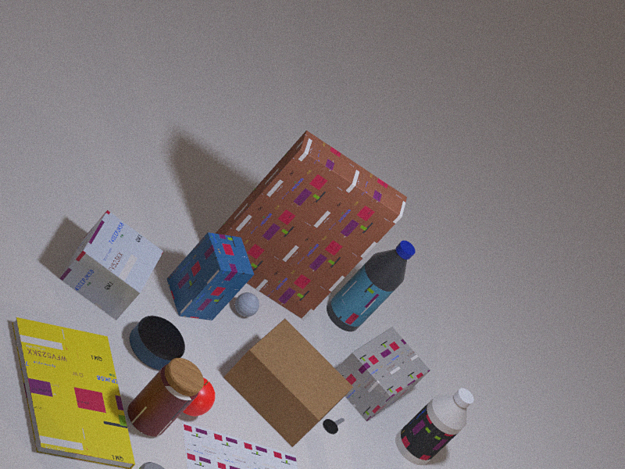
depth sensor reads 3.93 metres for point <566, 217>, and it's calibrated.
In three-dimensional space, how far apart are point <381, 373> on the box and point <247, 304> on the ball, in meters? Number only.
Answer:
0.18
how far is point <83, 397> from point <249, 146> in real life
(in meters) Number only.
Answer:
0.6
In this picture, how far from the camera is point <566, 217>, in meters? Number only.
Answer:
3.93
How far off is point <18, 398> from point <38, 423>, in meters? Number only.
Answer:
0.04
